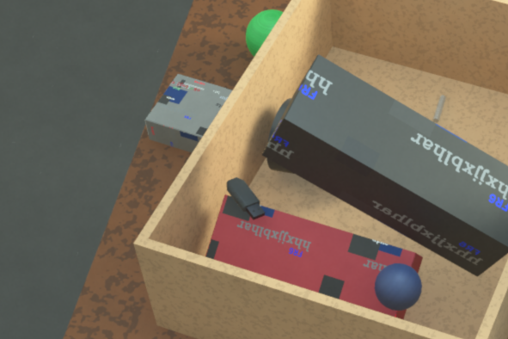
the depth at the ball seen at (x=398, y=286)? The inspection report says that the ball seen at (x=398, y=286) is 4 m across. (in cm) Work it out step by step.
4 m can't be right, so I'll go by the picture.
Physical size ≈ 3.8 cm
Endpoints: (375, 286), (421, 286)
Size in the image = 421 − 375 = 46 px
Focal length ≈ 1150 px
Depth = focal length × physical size ÷ size in the image = 1150 × 3.8 ÷ 46 = 95.0 cm
